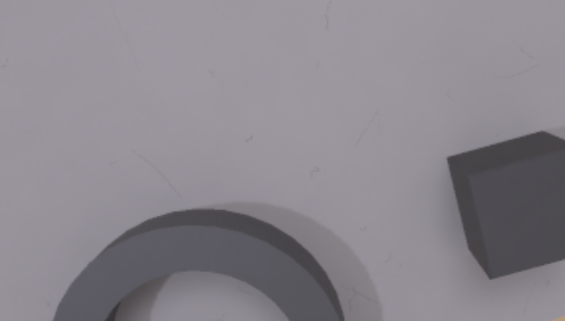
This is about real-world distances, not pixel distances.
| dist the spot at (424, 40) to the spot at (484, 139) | 4.3 cm. |
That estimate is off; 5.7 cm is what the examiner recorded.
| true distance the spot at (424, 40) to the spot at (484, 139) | 5.7 cm. |
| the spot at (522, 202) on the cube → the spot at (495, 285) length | 7.5 cm. |
